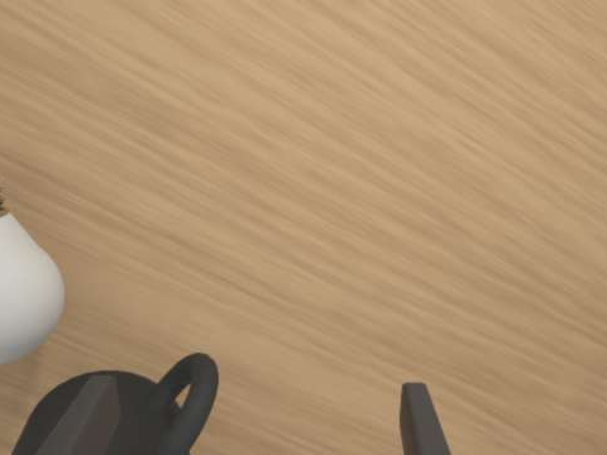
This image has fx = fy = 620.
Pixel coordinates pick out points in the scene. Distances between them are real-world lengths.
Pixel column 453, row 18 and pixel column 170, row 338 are 0.187 m apart.
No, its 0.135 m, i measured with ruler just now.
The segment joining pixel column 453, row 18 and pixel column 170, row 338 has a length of 0.135 m.
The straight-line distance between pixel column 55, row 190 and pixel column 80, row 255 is 0.021 m.
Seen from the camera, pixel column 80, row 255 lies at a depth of 0.187 m.
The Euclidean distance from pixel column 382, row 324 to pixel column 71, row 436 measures 0.135 m.
